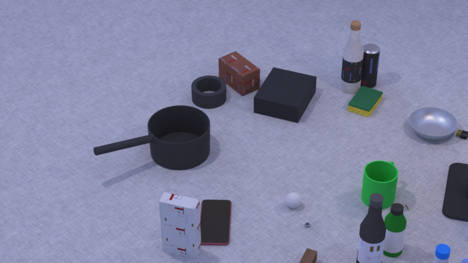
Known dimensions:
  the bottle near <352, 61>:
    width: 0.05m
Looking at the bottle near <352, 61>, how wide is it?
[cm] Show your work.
Physical size = 5.0 cm (as stated)
So the width is 5.0 cm.
